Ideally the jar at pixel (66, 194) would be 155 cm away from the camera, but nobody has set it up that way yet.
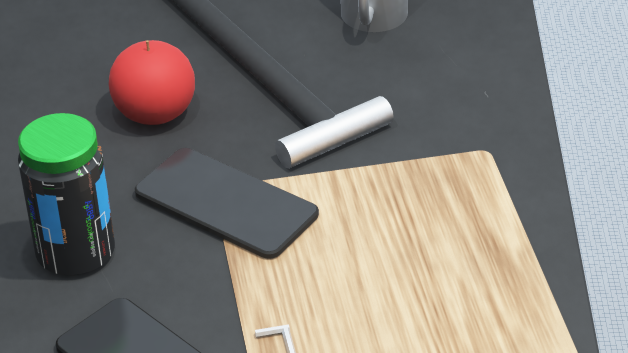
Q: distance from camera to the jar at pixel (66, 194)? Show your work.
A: Real size ≈ 6.5 cm
Edges: (25, 201), (106, 187)
Size in the image = √((106 - 25)² + (201 - 187)²) = 82 px
Focal length ≈ 1580 px
Depth = focal length · real size / size in the image = 1580 · 6.5 / 82 = 125.2 cm
